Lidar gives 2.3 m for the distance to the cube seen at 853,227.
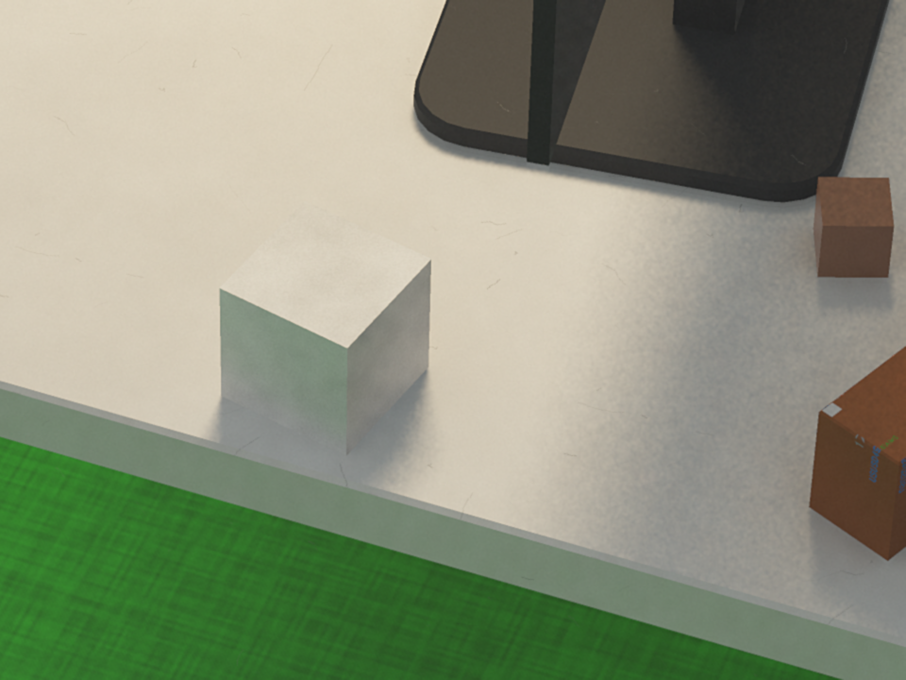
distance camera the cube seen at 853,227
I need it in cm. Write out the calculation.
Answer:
Distance ~ 230.0 cm (as stated)
Answer: 230.0 cm
